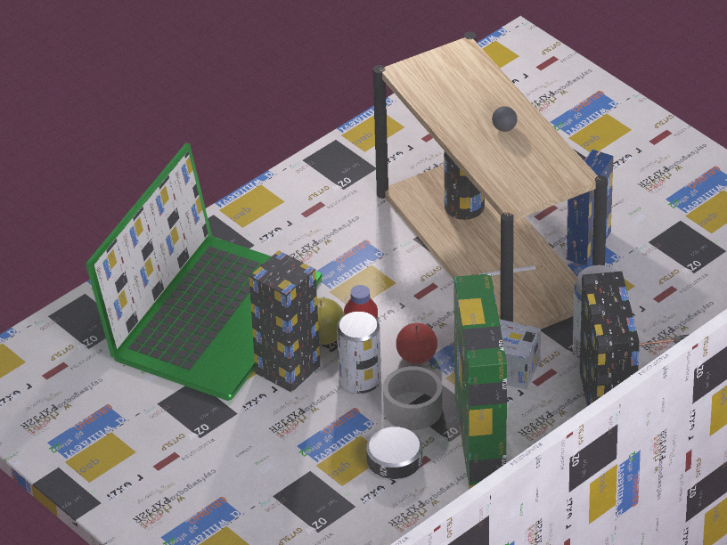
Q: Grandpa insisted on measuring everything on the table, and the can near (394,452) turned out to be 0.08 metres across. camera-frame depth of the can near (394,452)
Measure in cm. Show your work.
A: Actual size ≈ 8.0 cm (from the question)
Edge pixels: (366, 452), (421, 452)
Size in pixels = 421 - 366 = 55 px
Focal length ≈ 3430 px
Distance from the camera = focal length · actual size / size in pixels = 3430 · 8.0 / 55 = 498.9 cm
